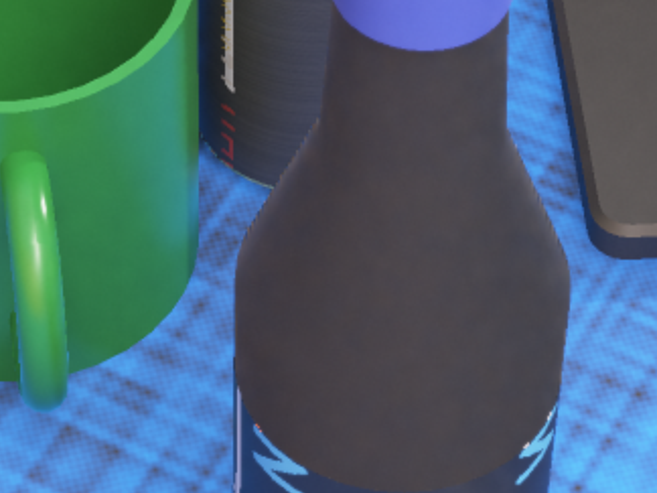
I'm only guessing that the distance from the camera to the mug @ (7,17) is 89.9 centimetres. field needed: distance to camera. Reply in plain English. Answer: The camera is separated from the mug @ (7,17) by 83.5 centimetres.
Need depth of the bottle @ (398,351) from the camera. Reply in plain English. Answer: The bottle @ (398,351) sits 62.7 centimetres from the camera.
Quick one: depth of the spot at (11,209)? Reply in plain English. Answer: Measured from the camera, the spot at (11,209) is 74.1 centimetres away.
